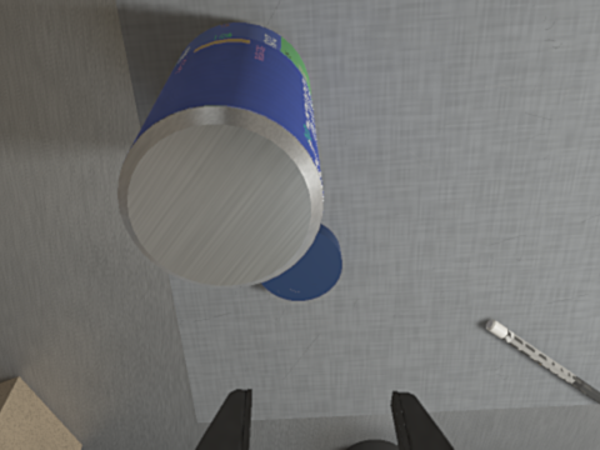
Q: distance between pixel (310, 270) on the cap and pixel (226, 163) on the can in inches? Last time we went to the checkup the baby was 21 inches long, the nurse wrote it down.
6.4

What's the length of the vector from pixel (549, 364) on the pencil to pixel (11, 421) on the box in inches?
13.1

